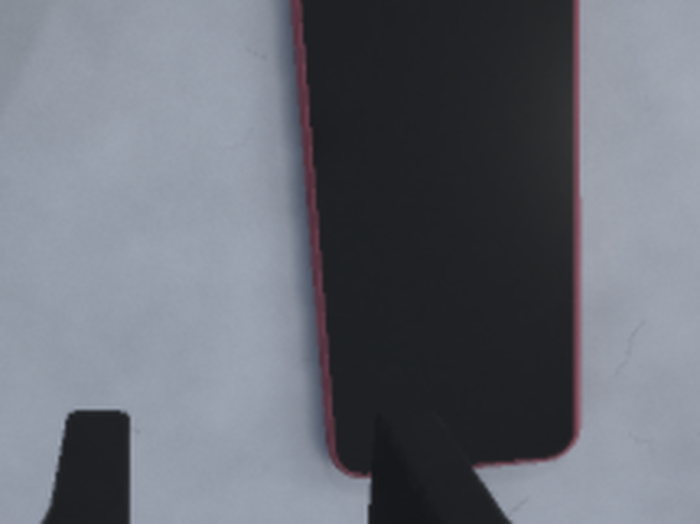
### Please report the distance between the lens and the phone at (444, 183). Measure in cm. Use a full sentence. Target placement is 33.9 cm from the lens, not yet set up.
The depth at the phone at (444, 183) is 27.6 cm.

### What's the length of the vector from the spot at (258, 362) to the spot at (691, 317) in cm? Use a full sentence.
The Euclidean distance from the spot at (258, 362) to the spot at (691, 317) measures 11.8 cm.

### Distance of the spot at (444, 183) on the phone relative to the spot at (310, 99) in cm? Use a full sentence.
The segment joining the spot at (444, 183) on the phone and the spot at (310, 99) has a length of 4.1 cm.

